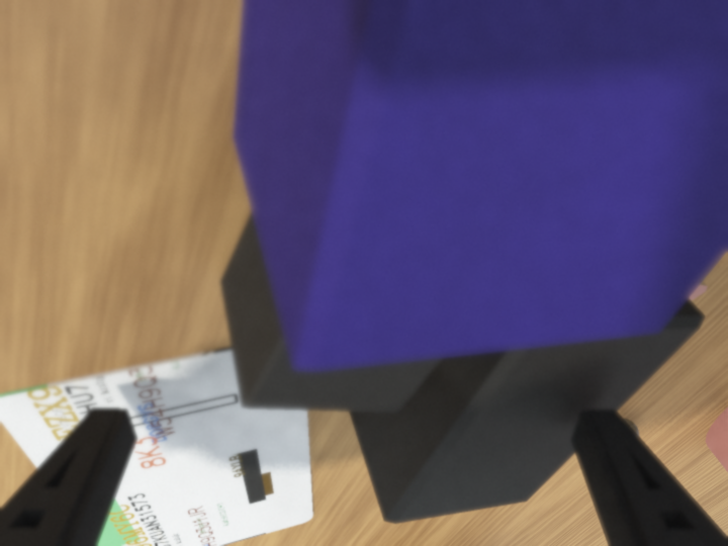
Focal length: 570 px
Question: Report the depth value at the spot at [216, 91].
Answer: It's roughly 7.2 centimeters from the lens.

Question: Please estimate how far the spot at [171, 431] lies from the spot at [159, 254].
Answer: 4.7 centimeters

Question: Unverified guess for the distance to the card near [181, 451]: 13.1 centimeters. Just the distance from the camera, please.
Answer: It's about 12.3 centimeters away.

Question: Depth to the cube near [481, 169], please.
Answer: That's 3.8 centimeters.

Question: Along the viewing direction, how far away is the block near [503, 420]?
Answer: Estimated at 9.4 centimeters.

